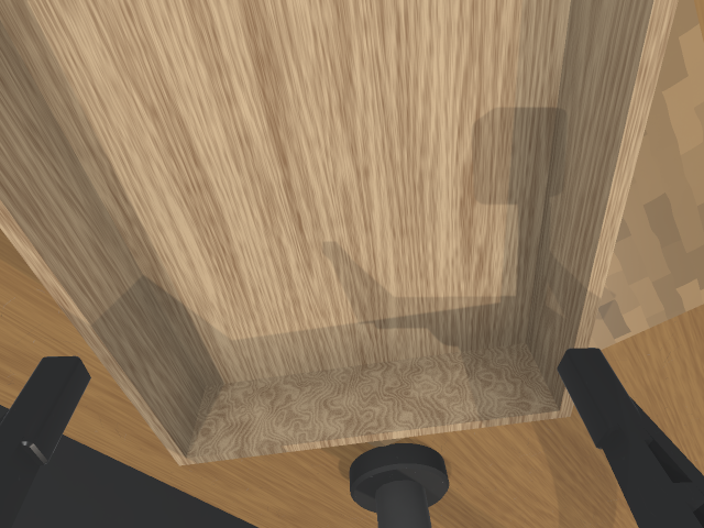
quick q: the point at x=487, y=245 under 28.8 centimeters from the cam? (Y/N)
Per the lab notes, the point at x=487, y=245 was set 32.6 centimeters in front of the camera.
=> N
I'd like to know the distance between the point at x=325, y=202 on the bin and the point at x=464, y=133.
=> About 10.1 centimeters
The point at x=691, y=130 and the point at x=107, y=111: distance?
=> About 36.5 centimeters
